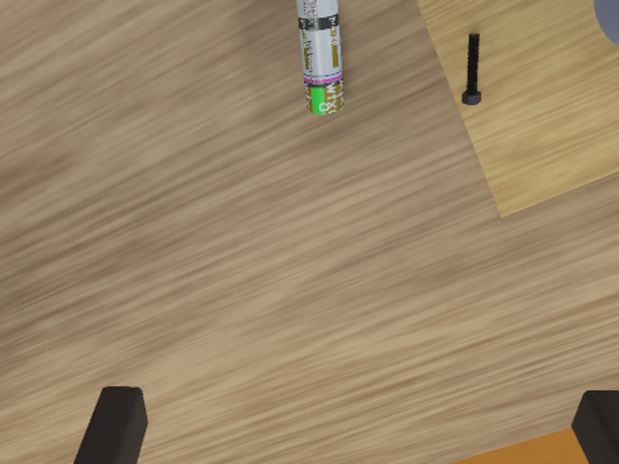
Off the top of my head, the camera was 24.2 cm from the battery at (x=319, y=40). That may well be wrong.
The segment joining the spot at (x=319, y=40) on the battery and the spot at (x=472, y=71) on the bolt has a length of 8.6 cm.
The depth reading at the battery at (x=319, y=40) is 28.7 cm.
